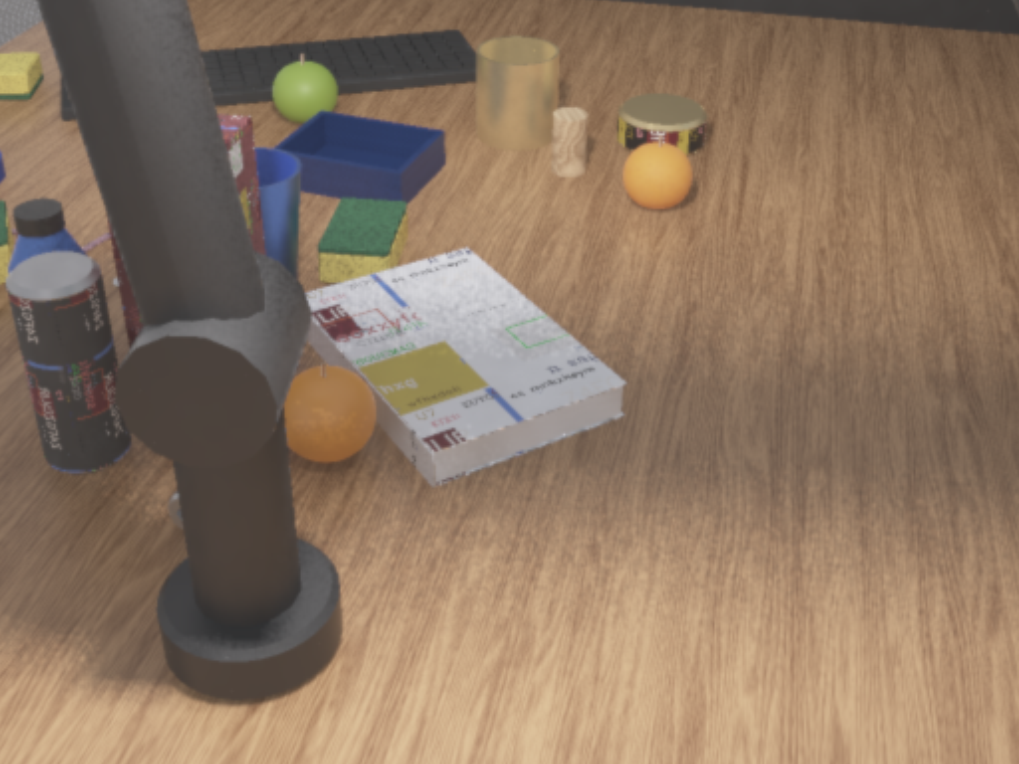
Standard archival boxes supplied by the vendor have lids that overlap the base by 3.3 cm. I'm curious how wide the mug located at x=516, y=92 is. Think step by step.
Depth ≈ 119.9 cm
Opposite edges: (478, 93), (556, 93)
Span in pixels = 556 - 478 = 78 px
Focal length ≈ 1280 px
Actual span = depth * span in pixels / focal length = 119.9 * 78 / 1280 = 7.3 cm
